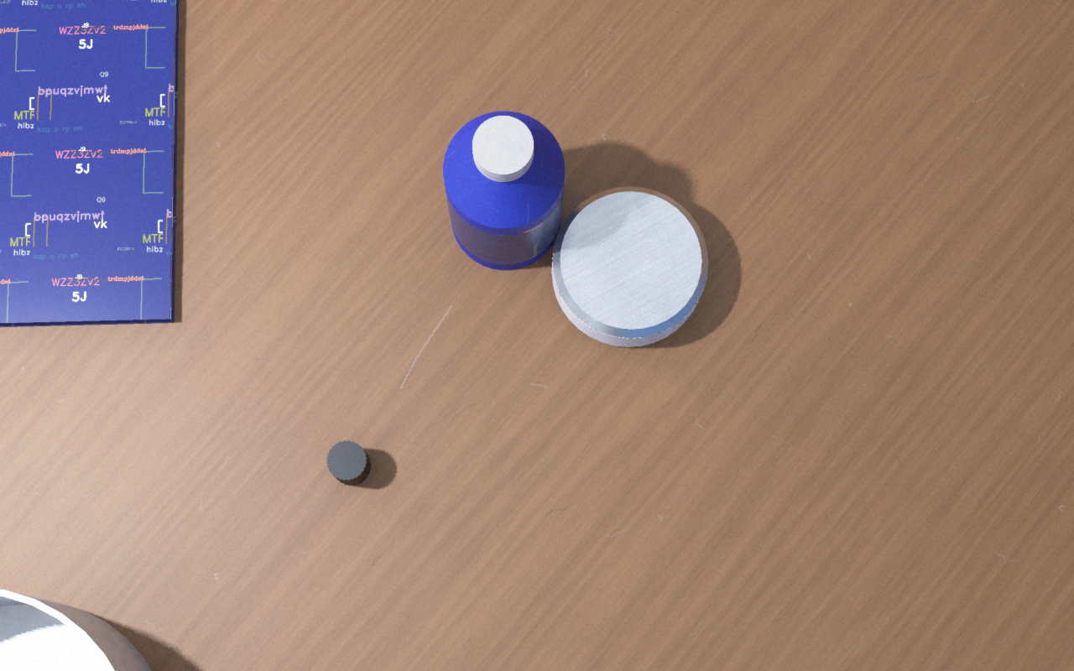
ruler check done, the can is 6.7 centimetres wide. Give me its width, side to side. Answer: 6.7 centimetres
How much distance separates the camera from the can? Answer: 72.5 centimetres
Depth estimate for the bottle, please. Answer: 66.5 centimetres
